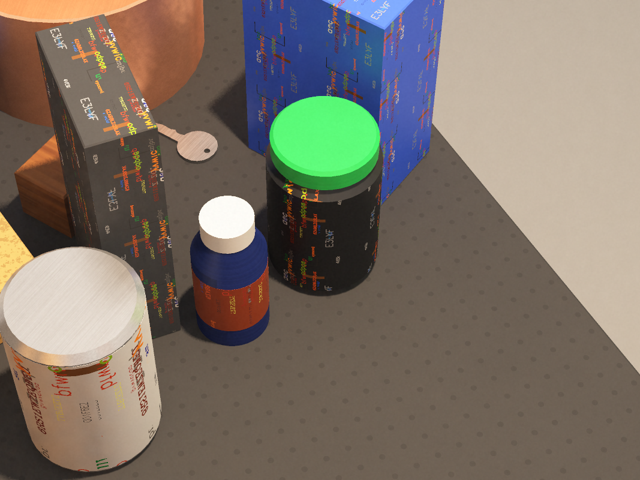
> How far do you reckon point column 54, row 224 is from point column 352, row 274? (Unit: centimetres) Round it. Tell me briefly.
roughly 19 centimetres
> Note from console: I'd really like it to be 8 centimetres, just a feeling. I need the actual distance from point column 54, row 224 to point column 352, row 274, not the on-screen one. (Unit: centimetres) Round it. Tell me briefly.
19 centimetres
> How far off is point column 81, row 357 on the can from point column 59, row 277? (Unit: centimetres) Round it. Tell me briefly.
That's roughly 5 centimetres.
